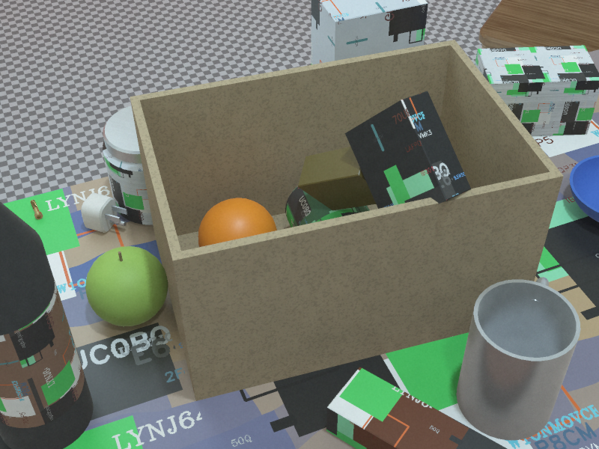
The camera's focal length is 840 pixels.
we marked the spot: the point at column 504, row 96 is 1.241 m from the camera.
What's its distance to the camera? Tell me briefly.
The camera is 1.241 m from the point at column 504, row 96.
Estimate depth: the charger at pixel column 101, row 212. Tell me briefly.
1.124 m.
